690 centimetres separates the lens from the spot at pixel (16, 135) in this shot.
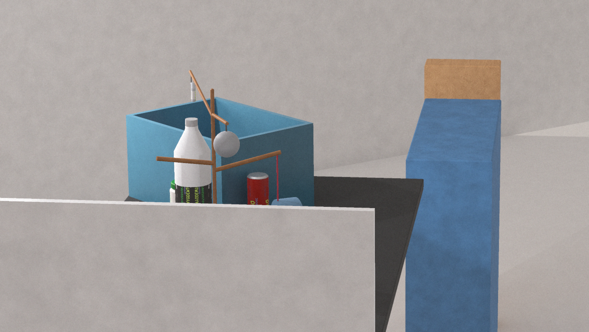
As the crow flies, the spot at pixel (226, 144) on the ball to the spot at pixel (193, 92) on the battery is 27 centimetres.
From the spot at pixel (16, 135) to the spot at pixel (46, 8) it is 47 centimetres.
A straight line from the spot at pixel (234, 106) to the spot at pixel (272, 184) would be 31 centimetres long.
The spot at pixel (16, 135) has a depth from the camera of 690 centimetres.
